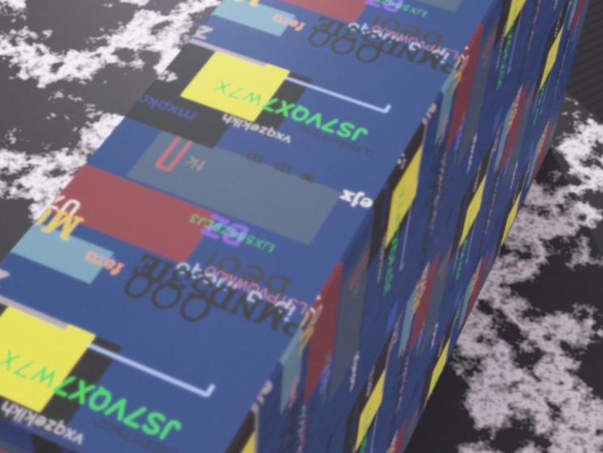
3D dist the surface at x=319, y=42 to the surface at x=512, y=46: 0.08 meters
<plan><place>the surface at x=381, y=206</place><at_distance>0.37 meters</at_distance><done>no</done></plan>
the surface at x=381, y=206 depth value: 0.24 meters
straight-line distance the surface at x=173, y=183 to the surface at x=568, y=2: 0.21 meters
